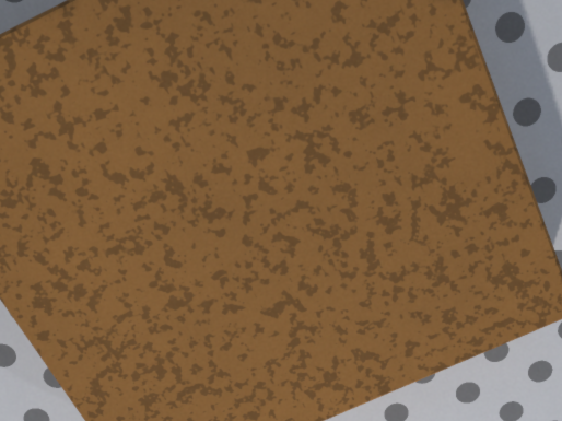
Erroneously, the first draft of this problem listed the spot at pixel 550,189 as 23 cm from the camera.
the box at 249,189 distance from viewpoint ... 14 cm.
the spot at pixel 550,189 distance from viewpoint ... 17 cm.
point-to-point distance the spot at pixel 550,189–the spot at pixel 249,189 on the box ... 8 cm.
